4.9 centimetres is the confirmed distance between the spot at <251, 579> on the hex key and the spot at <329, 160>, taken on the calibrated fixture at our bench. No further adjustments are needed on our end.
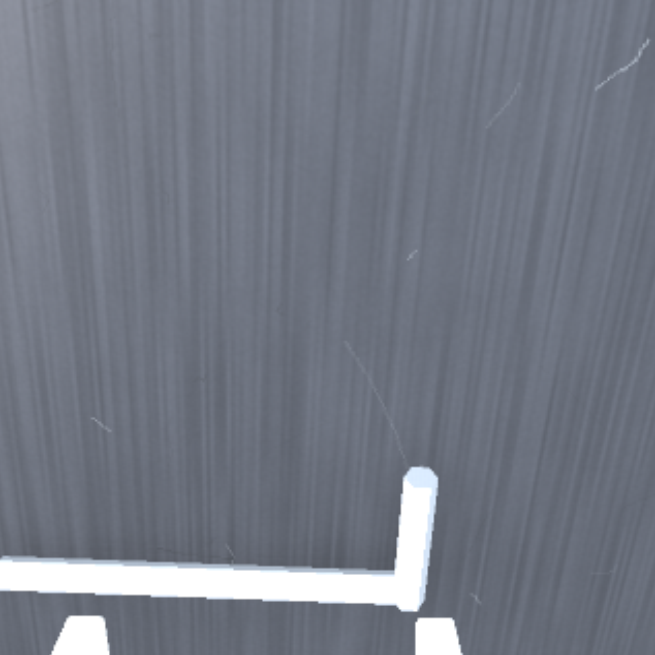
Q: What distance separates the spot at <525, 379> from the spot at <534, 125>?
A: Around 2.7 centimetres
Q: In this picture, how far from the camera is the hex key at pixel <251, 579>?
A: Around 10.6 centimetres
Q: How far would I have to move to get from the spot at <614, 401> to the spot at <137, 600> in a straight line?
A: Around 5.8 centimetres
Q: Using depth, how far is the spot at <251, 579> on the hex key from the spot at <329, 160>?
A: 4.9 centimetres
